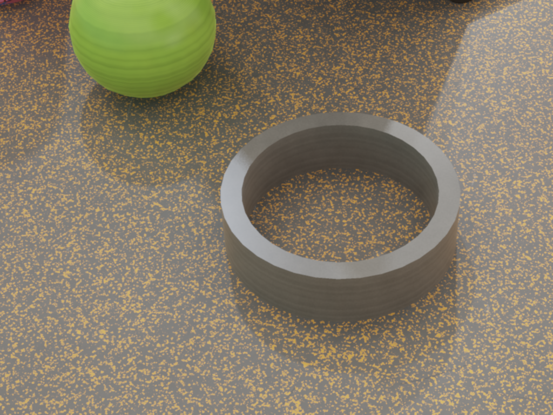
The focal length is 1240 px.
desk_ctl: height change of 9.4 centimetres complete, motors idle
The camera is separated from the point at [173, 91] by 55 centimetres.
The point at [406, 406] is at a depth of 43.3 centimetres.
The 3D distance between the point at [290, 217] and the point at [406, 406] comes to 10.3 centimetres.
